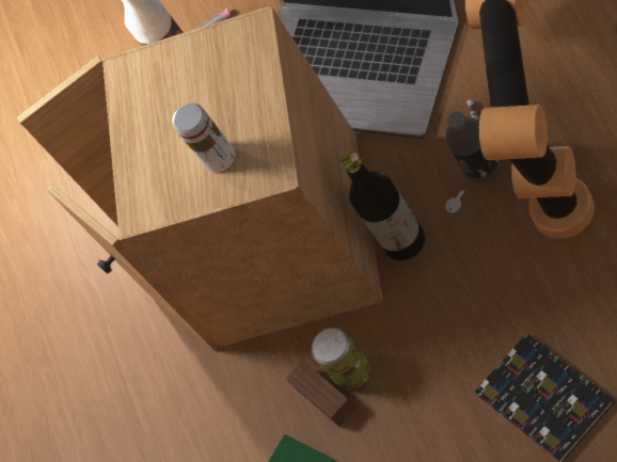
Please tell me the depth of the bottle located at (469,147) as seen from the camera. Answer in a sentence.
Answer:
I'd say 3.38 metres.
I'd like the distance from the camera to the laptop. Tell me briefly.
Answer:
Roughly 3.68 metres from the viewpoint.
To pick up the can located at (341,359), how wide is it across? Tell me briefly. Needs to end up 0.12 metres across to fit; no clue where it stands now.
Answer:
Looks like 0.06 metres.
